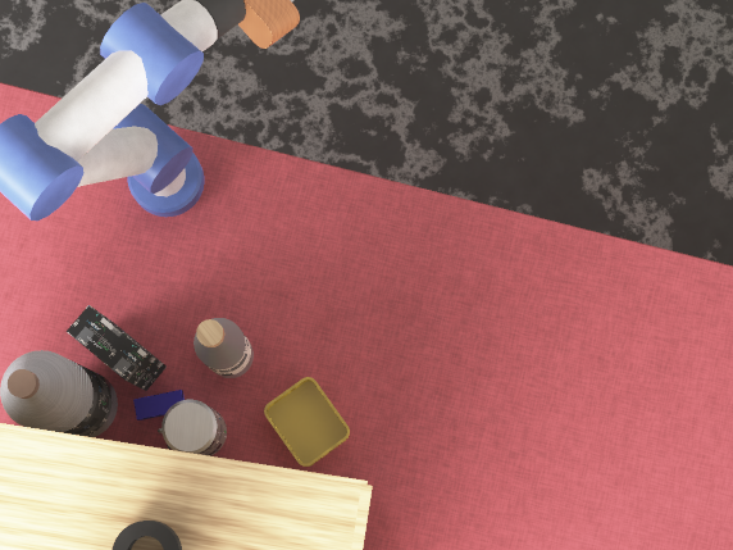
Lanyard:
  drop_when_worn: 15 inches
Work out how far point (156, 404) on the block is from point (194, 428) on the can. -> The Euclidean distance from point (156, 404) on the block to point (194, 428) on the can measures 5.1 inches.
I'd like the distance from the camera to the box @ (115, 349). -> The camera sees the box @ (115, 349) at a depth of 61.5 inches.
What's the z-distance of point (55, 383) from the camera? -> The range from the camera to point (55, 383) is 57 inches.
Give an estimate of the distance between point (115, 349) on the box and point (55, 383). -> Between point (115, 349) on the box and point (55, 383), the distance is 5 inches.
